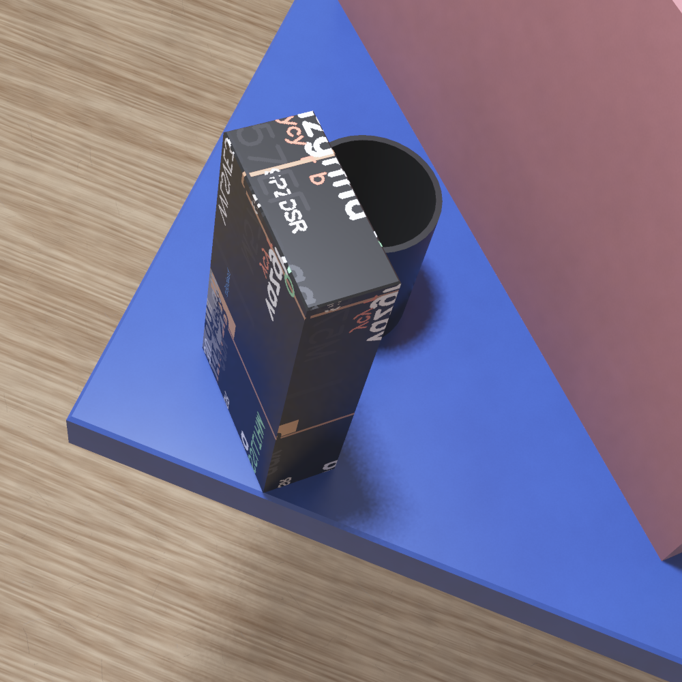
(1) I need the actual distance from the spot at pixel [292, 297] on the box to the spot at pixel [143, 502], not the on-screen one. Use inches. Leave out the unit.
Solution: 45.5
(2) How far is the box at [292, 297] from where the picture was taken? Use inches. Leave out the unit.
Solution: 16.9
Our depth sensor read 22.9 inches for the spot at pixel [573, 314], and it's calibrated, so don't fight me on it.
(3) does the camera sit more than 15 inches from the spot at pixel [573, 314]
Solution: yes
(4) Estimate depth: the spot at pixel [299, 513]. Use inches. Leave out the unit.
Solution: 22.2
